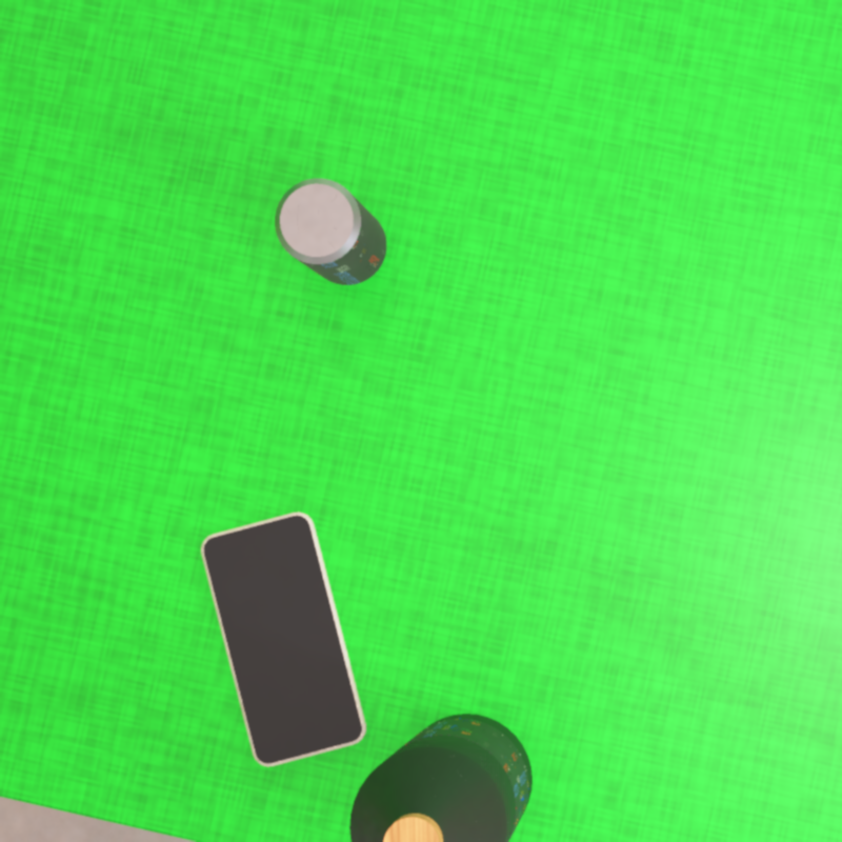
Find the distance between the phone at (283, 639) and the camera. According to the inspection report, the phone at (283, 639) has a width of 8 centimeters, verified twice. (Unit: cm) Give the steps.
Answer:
True span ~ 8.0 cm, as given
Endpoints: (227, 653), (339, 624)
Span in pixels = sqrt((339 - 227)**2 + (653 - 624)**2) = 116 px
Focal length ~ 2310 px
Depth = focal length * true span / span in pixels = 2310 * 8.0 / 116 = 159.3 cm
